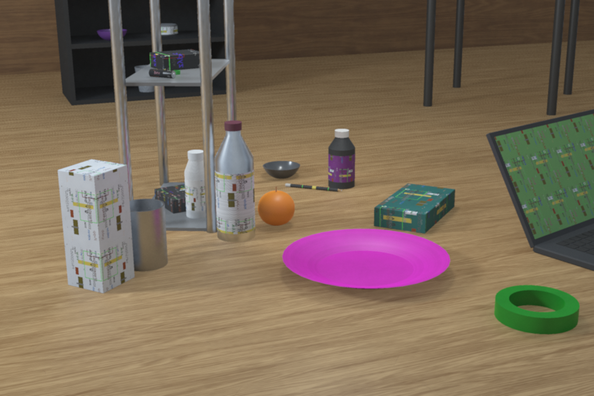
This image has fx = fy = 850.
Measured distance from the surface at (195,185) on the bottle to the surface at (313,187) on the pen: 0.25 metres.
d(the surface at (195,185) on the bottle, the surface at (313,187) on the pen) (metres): 0.25
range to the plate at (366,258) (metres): 1.13
